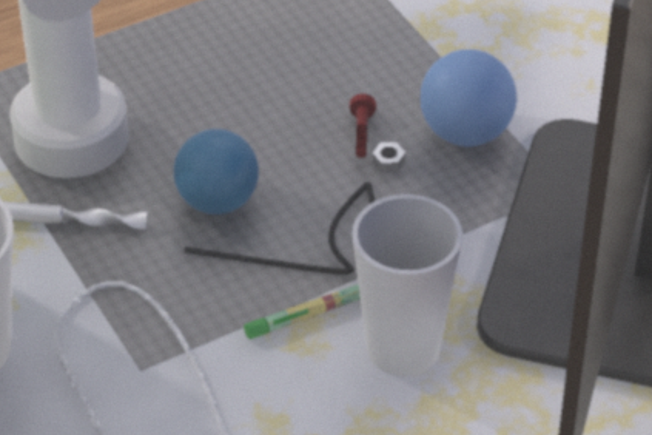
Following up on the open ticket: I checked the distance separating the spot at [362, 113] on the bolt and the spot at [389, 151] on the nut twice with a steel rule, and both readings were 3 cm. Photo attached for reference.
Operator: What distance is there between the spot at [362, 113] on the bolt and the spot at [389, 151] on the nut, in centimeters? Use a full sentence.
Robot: The distance from the spot at [362, 113] on the bolt to the spot at [389, 151] on the nut is 3 cm.
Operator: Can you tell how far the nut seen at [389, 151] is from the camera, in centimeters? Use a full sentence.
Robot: The camera sees the nut seen at [389, 151] at a depth of 117 cm.
